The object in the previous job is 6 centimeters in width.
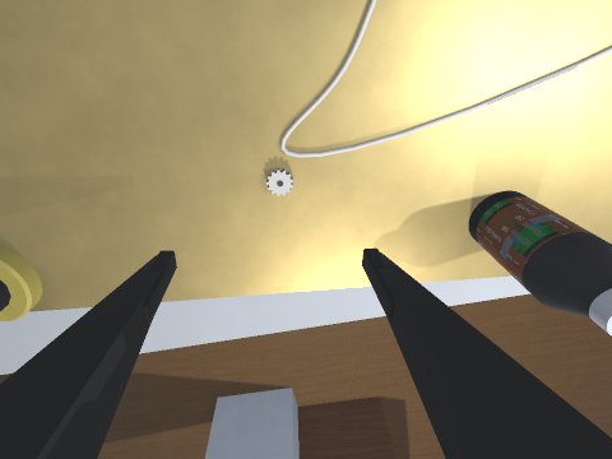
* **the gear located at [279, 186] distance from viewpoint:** 29.4 centimeters
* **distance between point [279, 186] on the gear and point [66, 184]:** 19.8 centimeters
